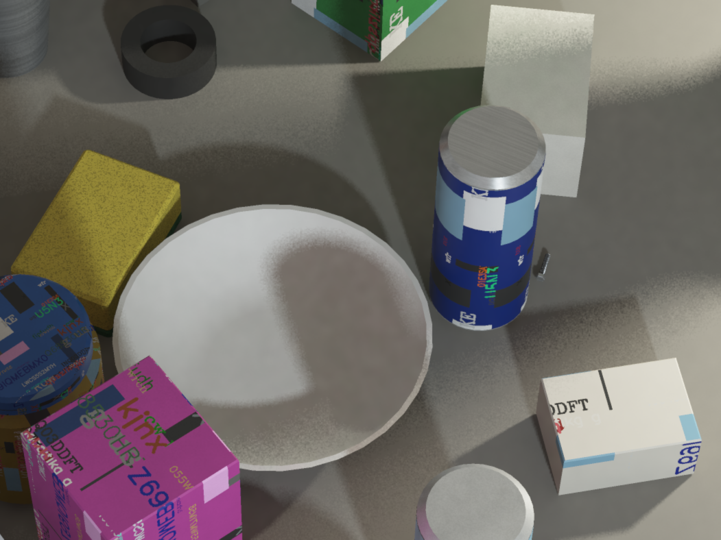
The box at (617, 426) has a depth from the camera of 1.29 m.
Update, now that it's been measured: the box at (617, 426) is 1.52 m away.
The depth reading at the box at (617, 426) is 1.52 m.
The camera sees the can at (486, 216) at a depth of 1.5 m.
